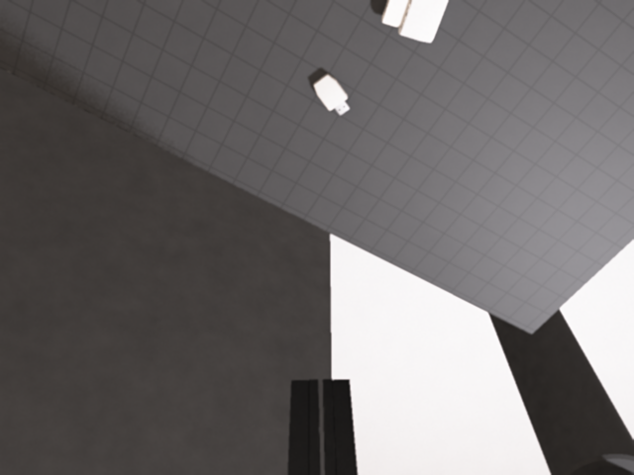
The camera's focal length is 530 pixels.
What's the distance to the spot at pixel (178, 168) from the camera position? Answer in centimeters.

about 103.8 cm

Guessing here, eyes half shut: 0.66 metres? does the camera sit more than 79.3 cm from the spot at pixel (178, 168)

yes

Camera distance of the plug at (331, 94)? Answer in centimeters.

about 33.8 cm

